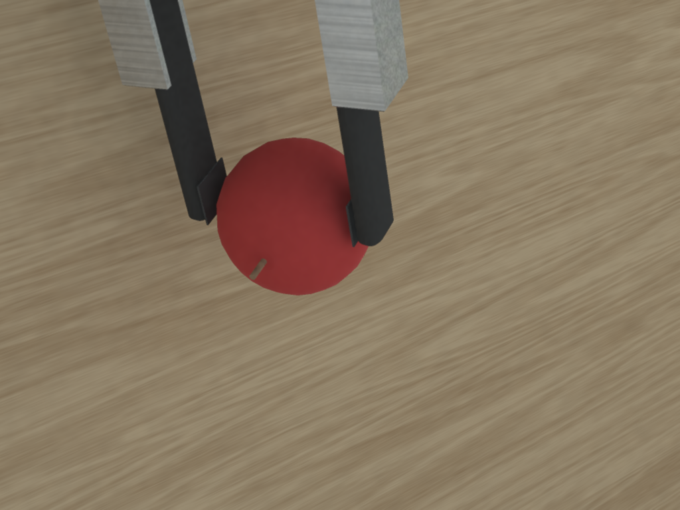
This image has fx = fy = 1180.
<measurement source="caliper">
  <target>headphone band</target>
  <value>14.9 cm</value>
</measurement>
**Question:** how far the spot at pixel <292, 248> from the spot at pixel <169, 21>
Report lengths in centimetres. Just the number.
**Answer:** 9.5

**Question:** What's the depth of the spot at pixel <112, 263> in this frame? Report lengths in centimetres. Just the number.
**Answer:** 51

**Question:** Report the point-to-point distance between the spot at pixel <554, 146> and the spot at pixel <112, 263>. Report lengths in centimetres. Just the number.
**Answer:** 27.7

